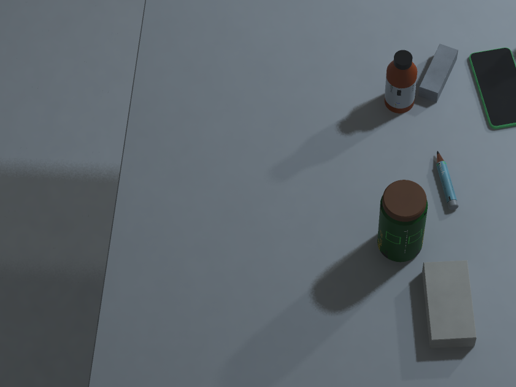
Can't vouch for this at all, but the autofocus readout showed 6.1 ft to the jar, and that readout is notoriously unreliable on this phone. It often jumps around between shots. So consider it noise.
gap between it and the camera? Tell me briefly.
In camera coordinates, the jar has a depth of 6.8 ft.

